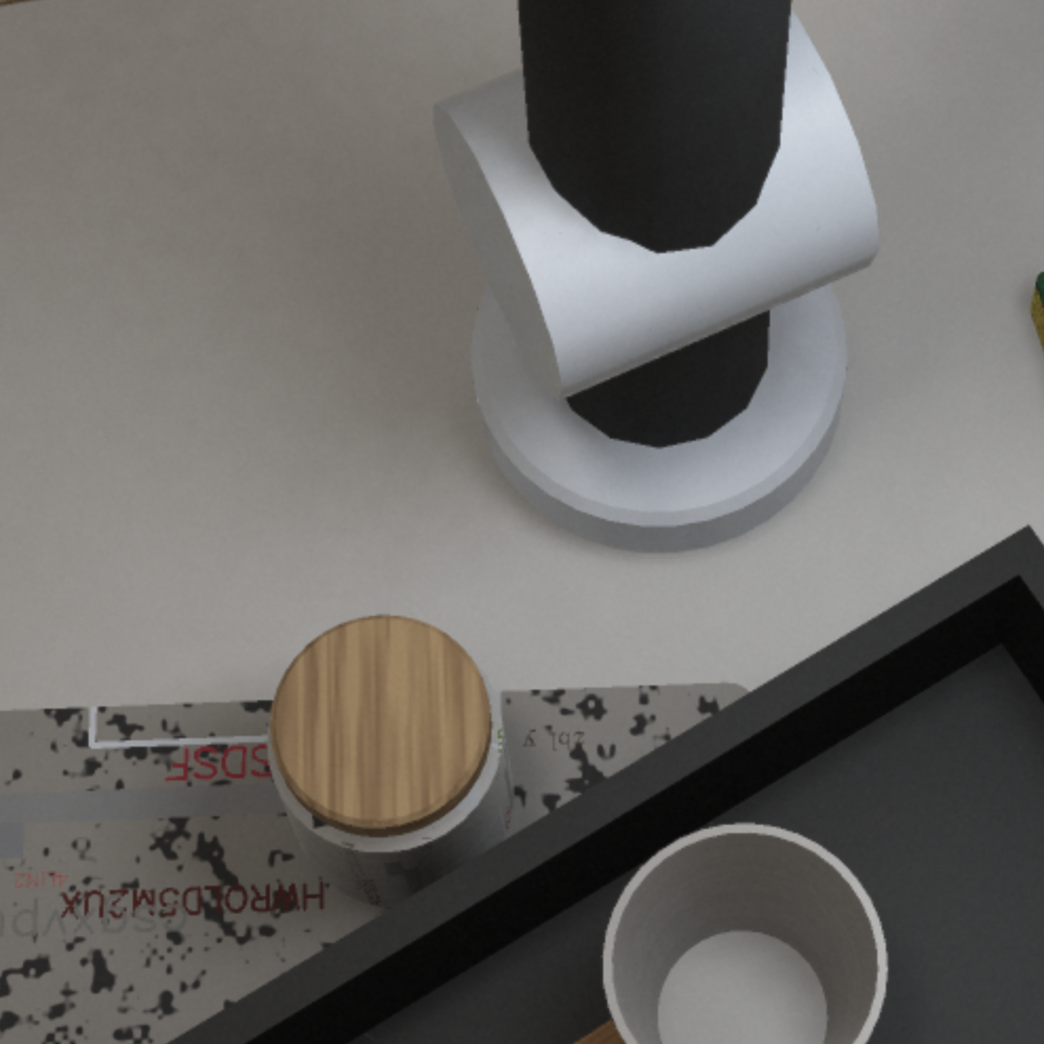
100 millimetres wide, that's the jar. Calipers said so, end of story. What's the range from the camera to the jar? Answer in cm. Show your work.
Real size ≈ 10.0 cm (from the question)
Edge pixels: (285, 805), (497, 700)
Apparent size = sqrt((497 - 285)^2 + (805 - 700)^2) = 237 px
Focal length ≈ 3220 px
Distance = focal length * real size / apparent size = 3220 * 10.0 / 237 = 135.9 cm
